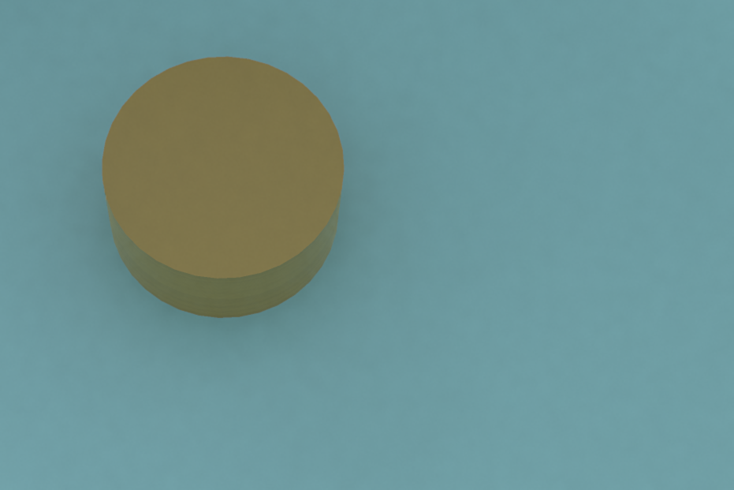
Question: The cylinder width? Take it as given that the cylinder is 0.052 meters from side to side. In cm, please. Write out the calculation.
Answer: Physical size: about 5.2 cm (your figure)
So the width is 5.2 cm.
